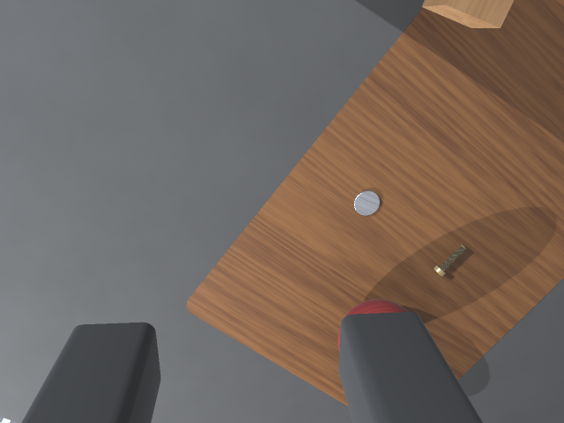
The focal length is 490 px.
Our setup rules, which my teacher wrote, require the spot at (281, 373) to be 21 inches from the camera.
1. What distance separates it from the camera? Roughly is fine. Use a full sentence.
In camera coordinates, the spot at (281, 373) has a depth of 17 inches.
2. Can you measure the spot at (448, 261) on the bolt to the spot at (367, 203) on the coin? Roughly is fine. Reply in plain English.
Straight-line distance, the spot at (448, 261) on the bolt to the spot at (367, 203) on the coin: 3 inches.
